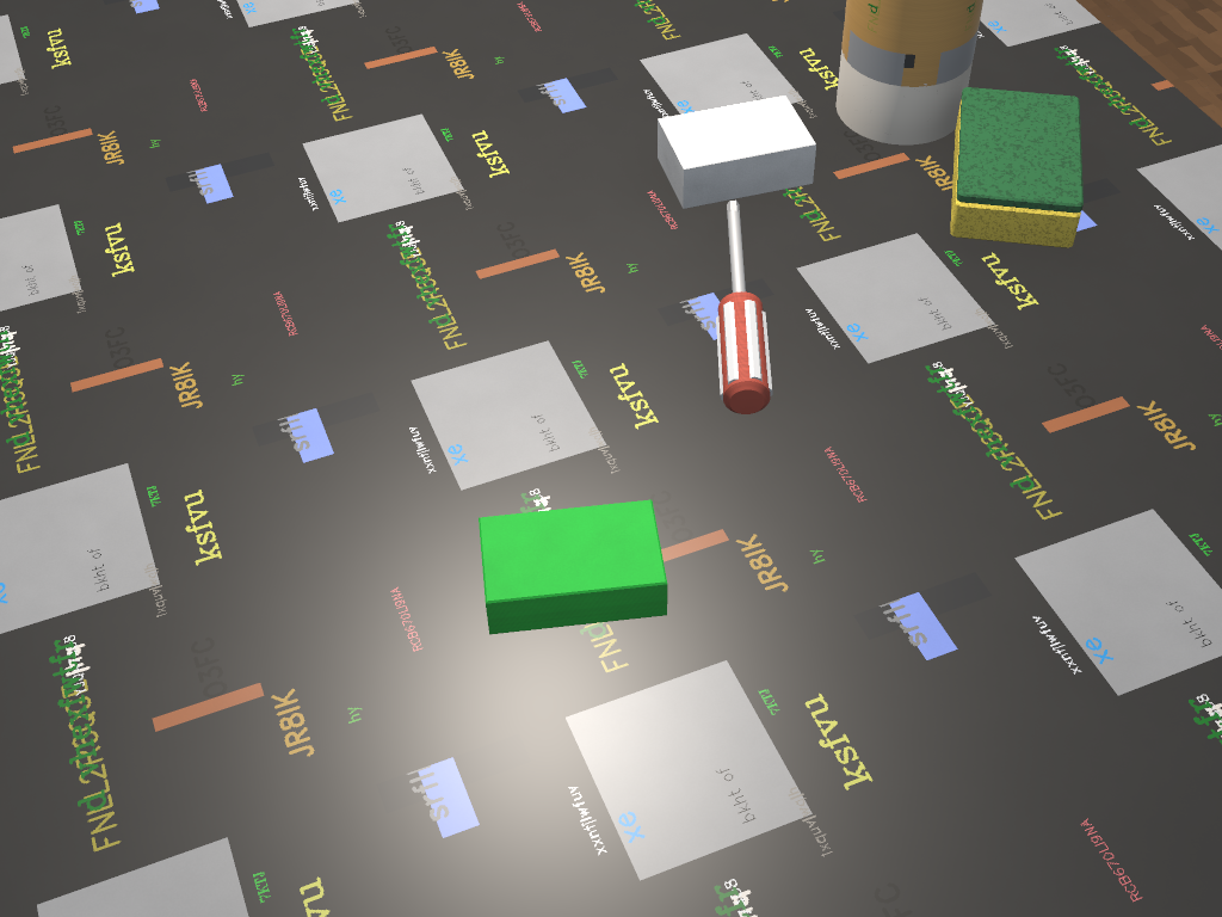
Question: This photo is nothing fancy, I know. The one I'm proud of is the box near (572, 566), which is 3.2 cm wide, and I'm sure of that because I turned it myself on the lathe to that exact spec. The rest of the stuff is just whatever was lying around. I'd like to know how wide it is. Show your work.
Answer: Actual size ≈ 3.2 cm (as stated)
No estimate is needed, so the answer is 3.2 cm.
